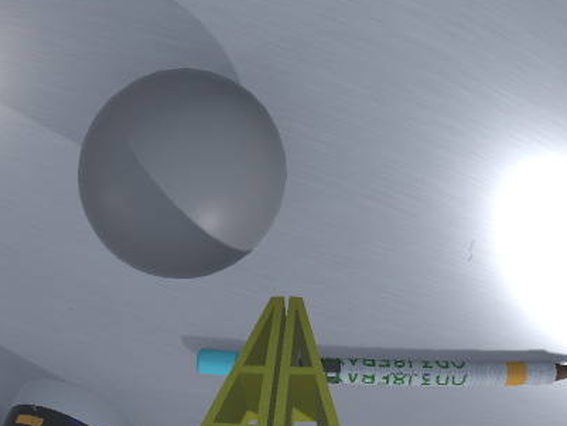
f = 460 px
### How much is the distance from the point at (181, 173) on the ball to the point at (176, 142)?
0.5 centimetres

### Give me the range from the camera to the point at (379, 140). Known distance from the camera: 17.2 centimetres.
17.2 centimetres

